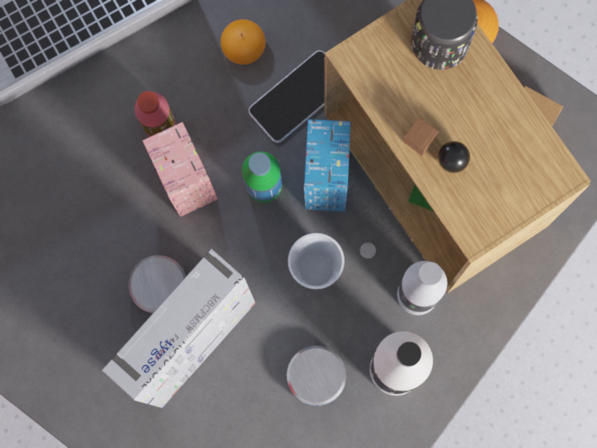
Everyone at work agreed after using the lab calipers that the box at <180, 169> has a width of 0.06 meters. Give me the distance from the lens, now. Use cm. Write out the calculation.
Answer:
Real size = 6.0 cm, as given
Edge pixels: (160, 179), (200, 160)
Size in the image = √((200 - 160)² + (179 - 160)²) = 44 px
Focal length ≈ 1310 px
Depth = focal length × real size / size in the image = 1310 × 6.0 / 44 = 178.6 cm
